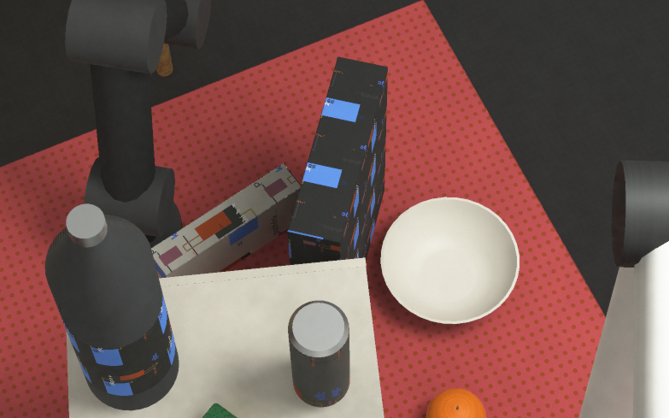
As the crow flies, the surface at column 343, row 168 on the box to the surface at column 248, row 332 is 0.2 m.
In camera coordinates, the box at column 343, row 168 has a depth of 1.73 m.
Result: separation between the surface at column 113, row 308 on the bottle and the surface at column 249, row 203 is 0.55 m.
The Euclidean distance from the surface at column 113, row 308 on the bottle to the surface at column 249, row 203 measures 0.55 m.
